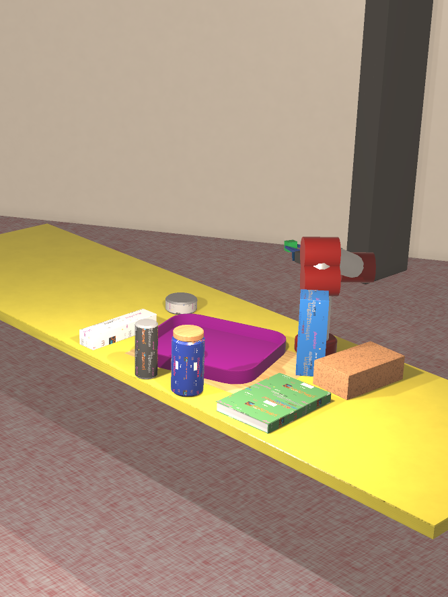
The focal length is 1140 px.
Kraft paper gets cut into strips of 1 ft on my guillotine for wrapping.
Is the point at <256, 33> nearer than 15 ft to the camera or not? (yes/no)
No
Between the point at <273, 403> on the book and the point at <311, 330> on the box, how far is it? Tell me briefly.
Close to 0.8 ft.
